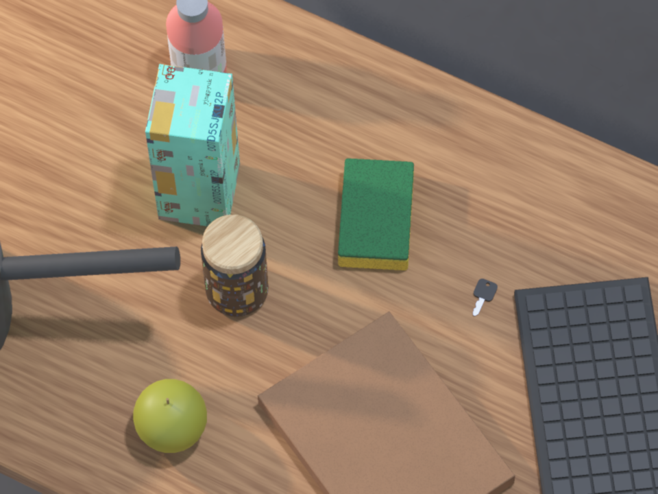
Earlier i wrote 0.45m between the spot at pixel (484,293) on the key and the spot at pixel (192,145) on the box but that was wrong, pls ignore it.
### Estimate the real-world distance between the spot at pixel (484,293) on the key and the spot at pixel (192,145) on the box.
0.33m

